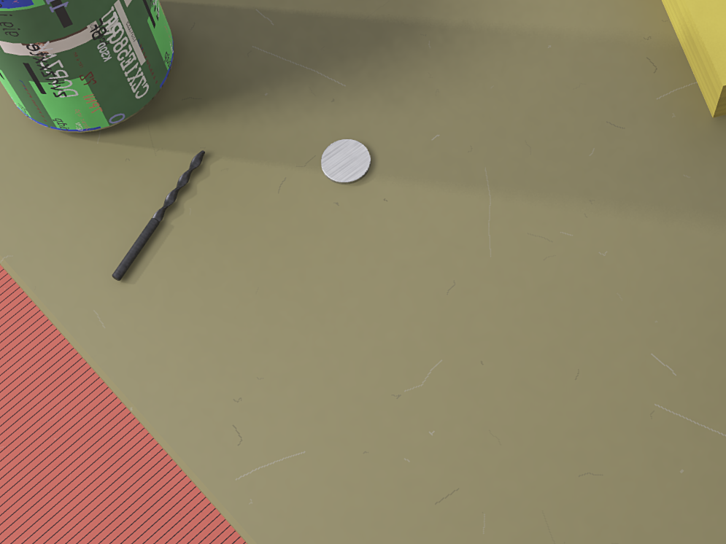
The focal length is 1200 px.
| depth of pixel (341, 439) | 15.6 inches |
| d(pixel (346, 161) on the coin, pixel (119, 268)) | 3.5 inches |
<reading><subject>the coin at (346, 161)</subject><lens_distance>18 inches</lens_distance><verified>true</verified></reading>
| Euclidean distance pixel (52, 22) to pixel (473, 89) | 6.3 inches |
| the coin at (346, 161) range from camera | 18 inches |
